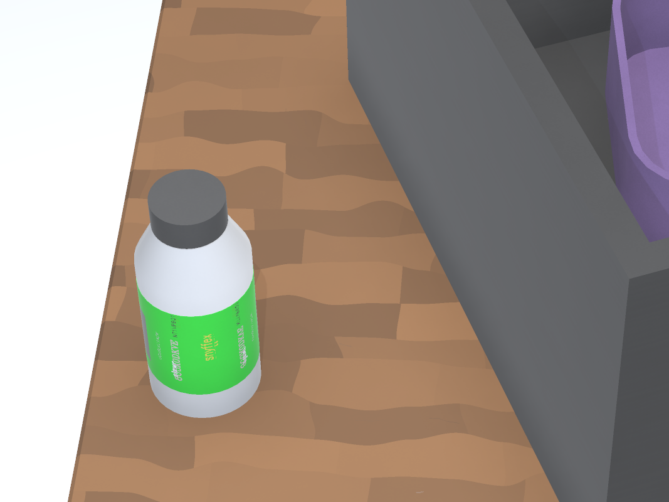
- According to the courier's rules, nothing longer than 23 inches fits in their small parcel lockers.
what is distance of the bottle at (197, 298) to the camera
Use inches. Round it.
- Estimated at 34 inches.
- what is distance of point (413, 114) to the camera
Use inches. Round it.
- Somewhere near 38 inches.
